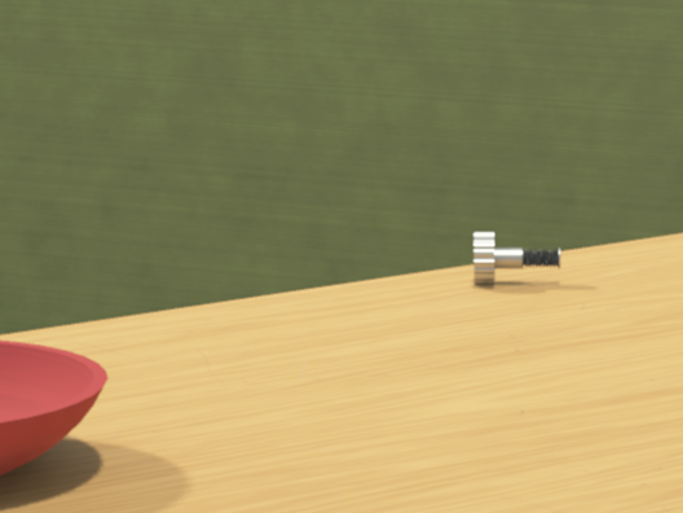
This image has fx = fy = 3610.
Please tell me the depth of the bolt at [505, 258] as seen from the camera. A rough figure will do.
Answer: 98 centimeters.
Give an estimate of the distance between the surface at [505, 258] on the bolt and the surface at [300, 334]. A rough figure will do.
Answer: 8 centimeters.
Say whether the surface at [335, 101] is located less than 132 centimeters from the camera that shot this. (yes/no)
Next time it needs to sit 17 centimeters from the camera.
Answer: No.
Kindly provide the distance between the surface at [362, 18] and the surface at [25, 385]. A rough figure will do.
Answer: 384 centimeters.
